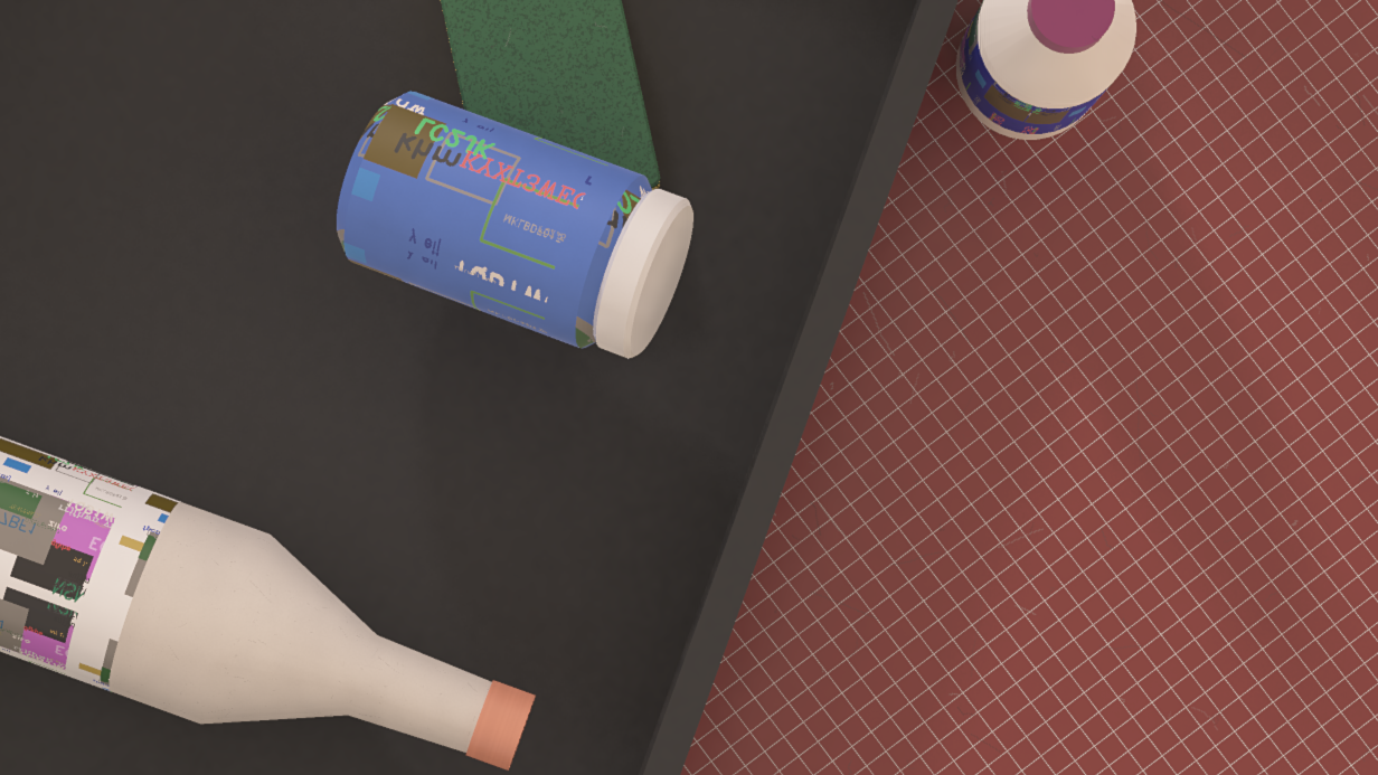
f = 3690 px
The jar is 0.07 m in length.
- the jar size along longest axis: 0.07 m
